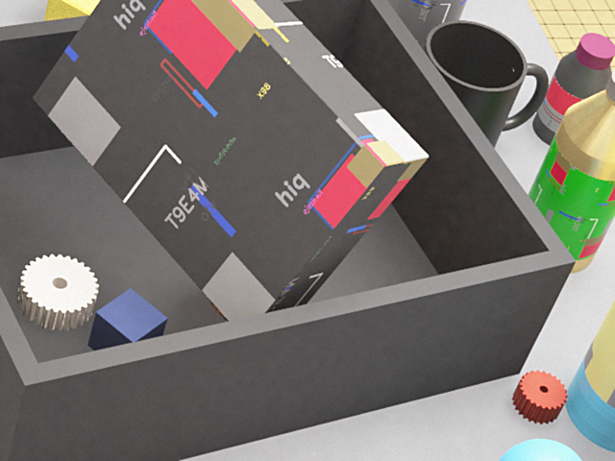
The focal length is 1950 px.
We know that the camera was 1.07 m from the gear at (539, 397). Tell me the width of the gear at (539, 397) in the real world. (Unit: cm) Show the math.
Depth = 107.0 cm (as stated)
Endpoints: (517, 385), (561, 408)
Apparent size = √((561 - 517)² + (408 - 385)²) = 50 px
Actual size = depth × apparent size / focal length = 107.0 × 50 / 1950 = 2.7 cm
